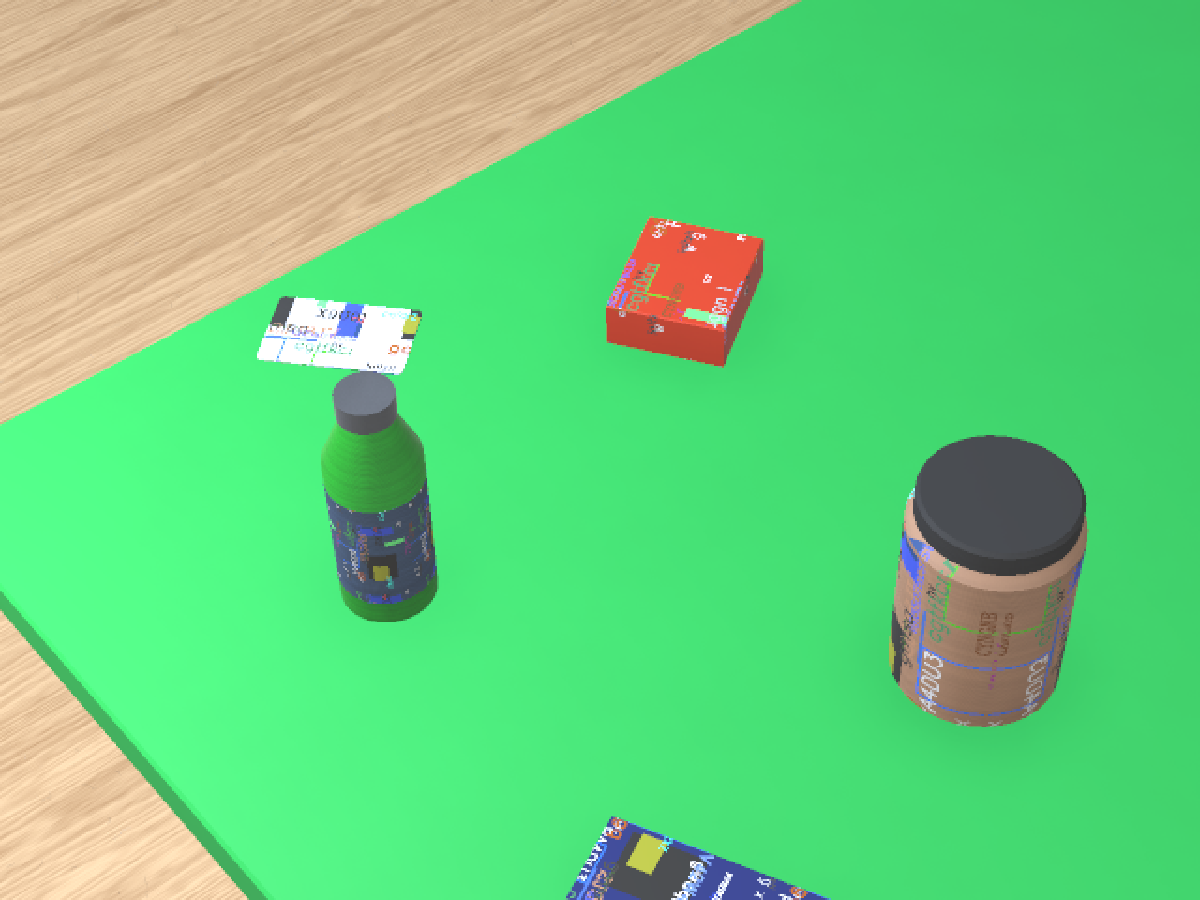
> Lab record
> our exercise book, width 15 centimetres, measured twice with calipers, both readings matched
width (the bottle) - 5 centimetres
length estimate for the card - 9 centimetres
